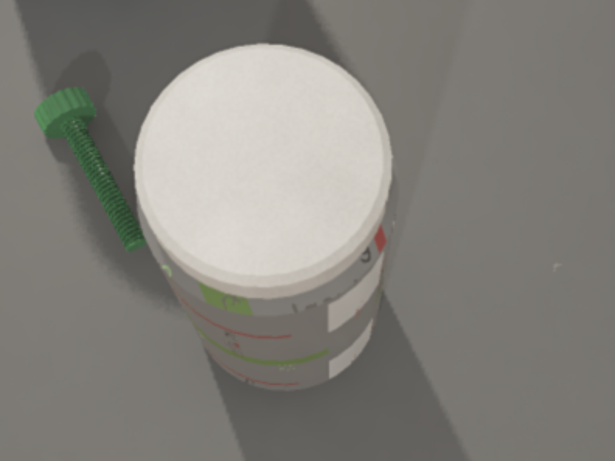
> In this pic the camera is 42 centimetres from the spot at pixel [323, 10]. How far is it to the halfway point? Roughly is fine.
21 centimetres.
